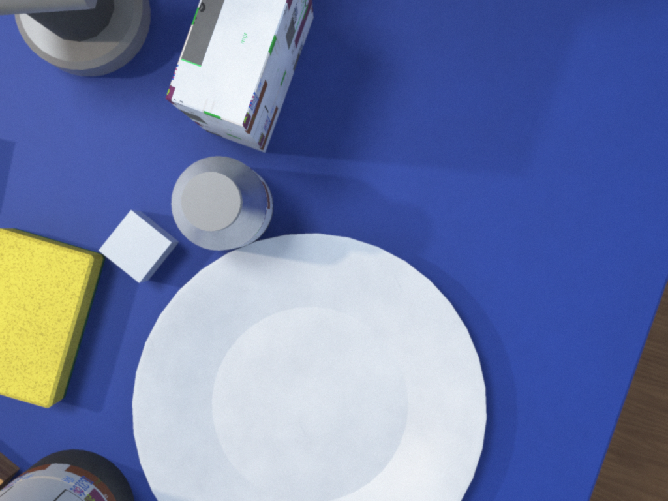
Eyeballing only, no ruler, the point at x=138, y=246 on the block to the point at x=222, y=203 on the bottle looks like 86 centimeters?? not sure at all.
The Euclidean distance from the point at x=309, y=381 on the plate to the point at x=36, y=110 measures 23.8 centimeters.
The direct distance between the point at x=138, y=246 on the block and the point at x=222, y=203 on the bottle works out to 10.8 centimeters.
